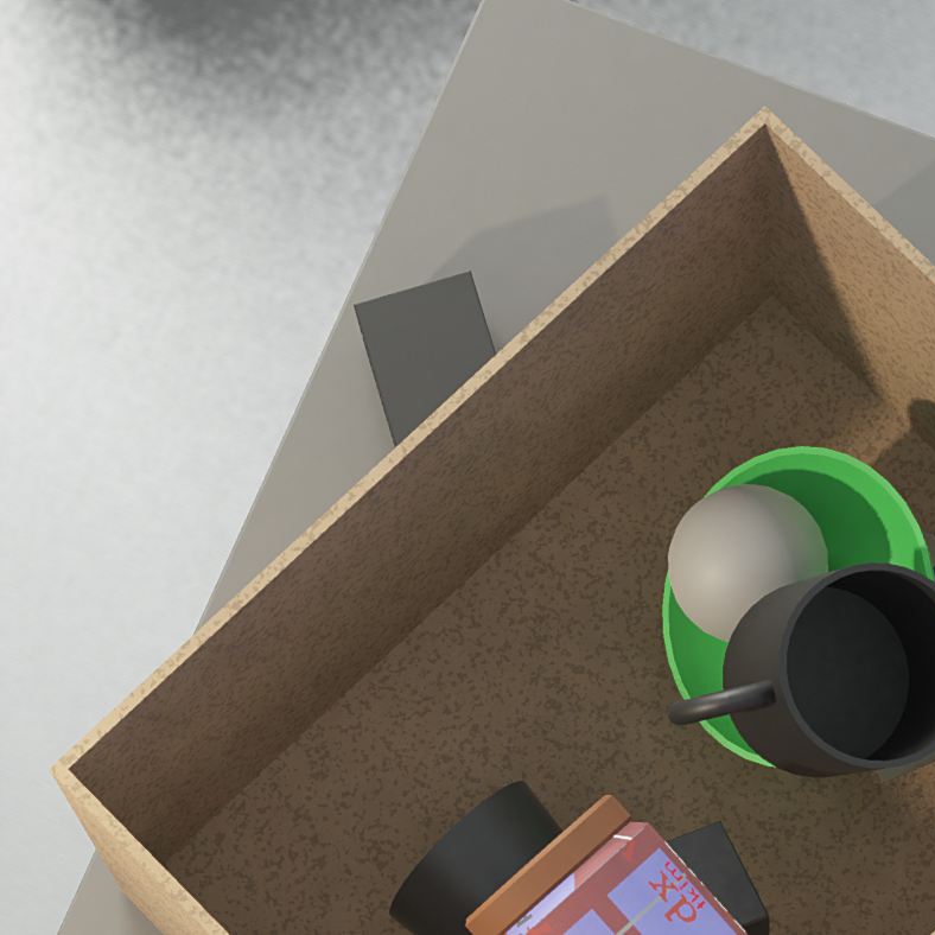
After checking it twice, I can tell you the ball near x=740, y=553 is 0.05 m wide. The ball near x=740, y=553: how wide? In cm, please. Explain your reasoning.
Actual span = 5.0 cm (from the question)
Answer: 5.0 cm
